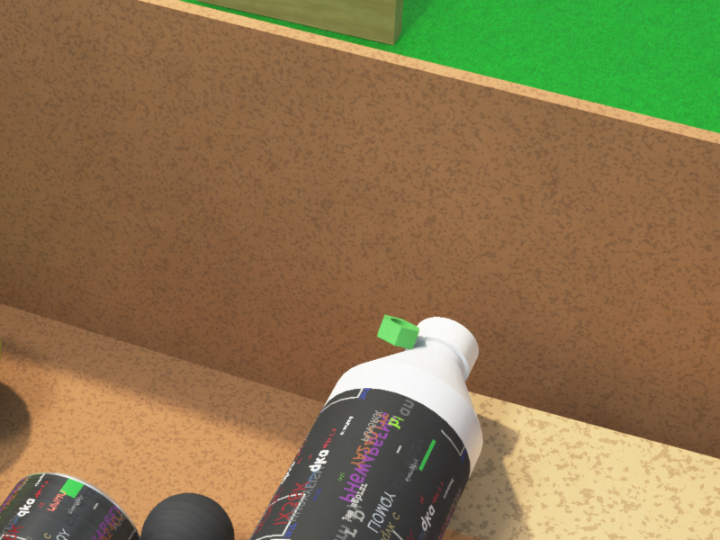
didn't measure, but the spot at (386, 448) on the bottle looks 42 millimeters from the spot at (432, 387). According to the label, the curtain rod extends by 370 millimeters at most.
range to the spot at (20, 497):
705 millimeters
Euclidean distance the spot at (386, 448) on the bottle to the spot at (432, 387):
39 millimeters
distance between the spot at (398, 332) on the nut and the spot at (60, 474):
161 millimeters
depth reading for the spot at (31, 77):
775 millimeters
